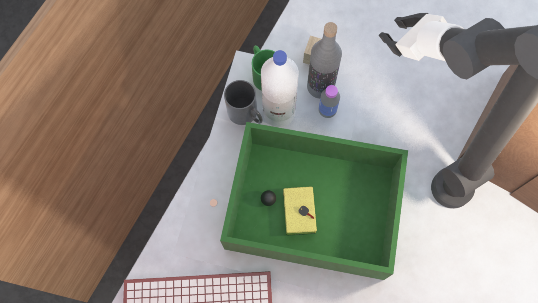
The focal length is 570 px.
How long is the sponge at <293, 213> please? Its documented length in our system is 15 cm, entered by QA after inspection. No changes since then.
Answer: 15 cm
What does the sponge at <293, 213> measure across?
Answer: 9 cm
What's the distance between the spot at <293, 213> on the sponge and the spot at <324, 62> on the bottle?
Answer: 49 cm
